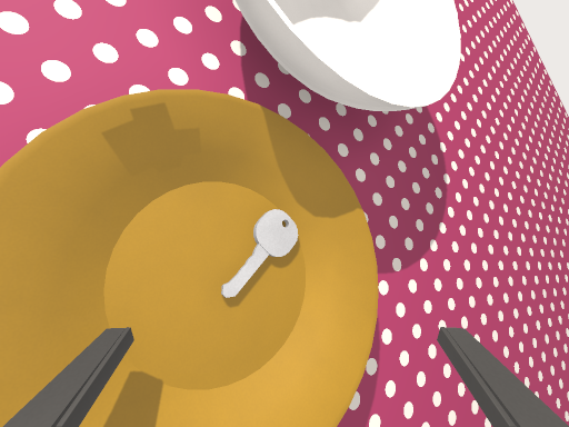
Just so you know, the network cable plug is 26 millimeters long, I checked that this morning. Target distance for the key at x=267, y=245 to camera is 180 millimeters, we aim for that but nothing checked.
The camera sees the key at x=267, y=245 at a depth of 130 millimeters.
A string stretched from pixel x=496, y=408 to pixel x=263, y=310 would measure 87 millimeters.
